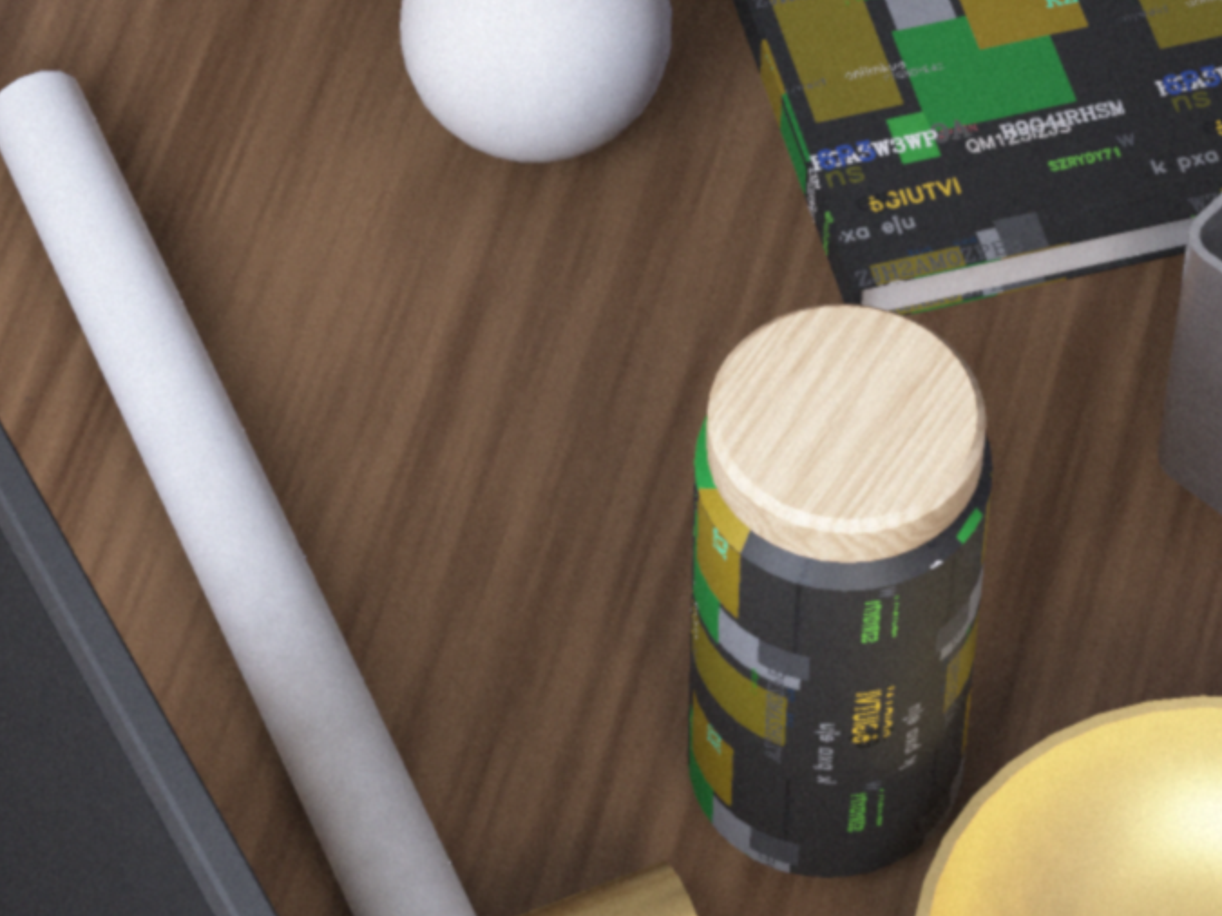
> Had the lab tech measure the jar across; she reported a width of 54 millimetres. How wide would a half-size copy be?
It works out to 27 millimetres.
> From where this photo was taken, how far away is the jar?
986 millimetres.
